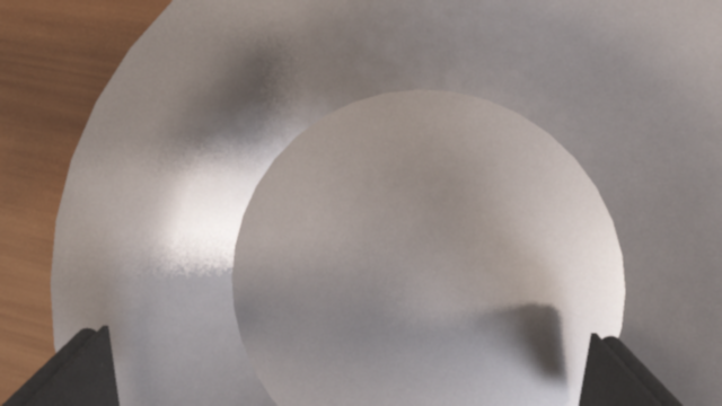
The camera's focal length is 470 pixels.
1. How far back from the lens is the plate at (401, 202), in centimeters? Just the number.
11
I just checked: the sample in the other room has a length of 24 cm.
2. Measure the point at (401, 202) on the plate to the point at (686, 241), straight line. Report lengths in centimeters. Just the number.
6
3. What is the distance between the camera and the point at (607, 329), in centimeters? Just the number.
10
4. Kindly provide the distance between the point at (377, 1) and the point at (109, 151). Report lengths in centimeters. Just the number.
7
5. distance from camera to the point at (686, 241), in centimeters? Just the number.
10
